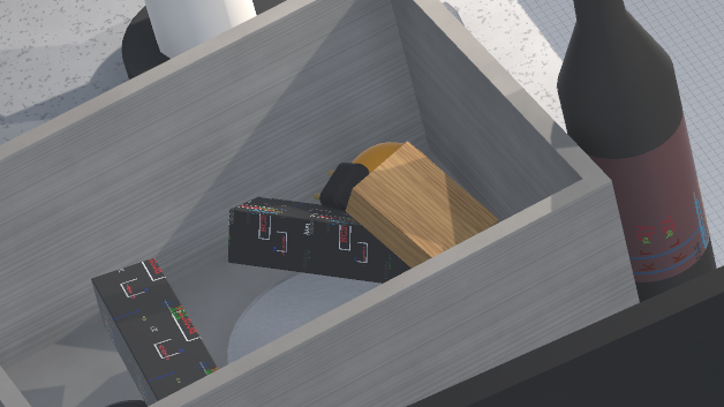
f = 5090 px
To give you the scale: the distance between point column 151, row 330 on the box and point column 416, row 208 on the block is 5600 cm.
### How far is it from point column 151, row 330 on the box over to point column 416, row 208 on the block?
That 5600 cm doesn't fit this picture. I'd estimate 19 cm.

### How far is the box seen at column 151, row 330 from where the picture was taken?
Approximately 328 cm

